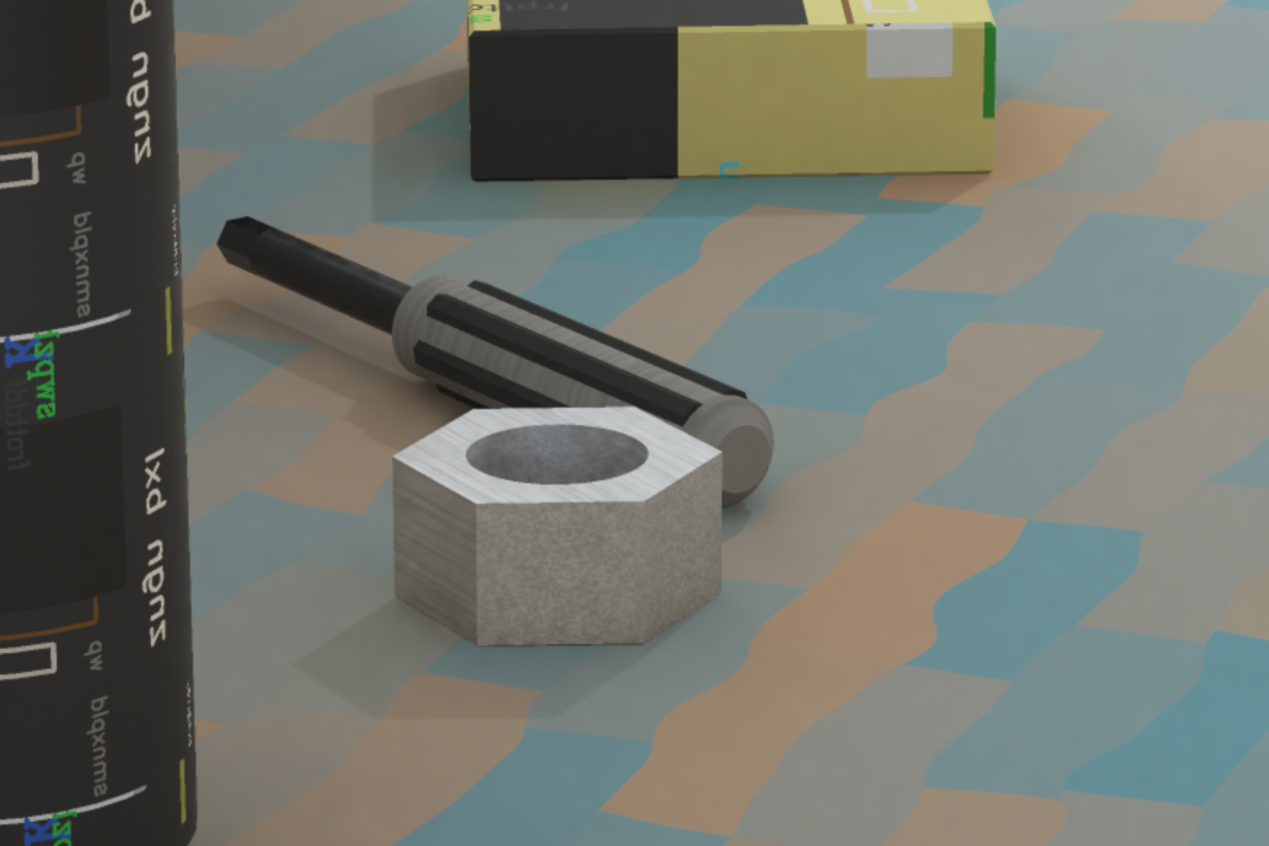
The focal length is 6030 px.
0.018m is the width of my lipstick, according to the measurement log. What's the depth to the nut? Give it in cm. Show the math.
Physical span ≈ 4.4 cm
Edges: (394, 528), (721, 524)
Span in pixels = √((721 − 394)² + (528 − 524)²) = 327 px
Distance = focal length × physical span ÷ span in pixels = 6030 × 4.4 ÷ 327 = 81.1 cm
